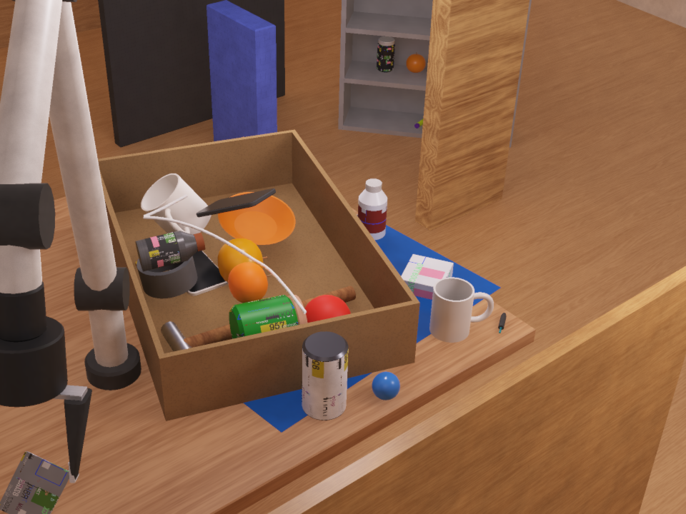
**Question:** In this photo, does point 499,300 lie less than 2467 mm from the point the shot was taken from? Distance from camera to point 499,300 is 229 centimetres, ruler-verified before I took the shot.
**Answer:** yes

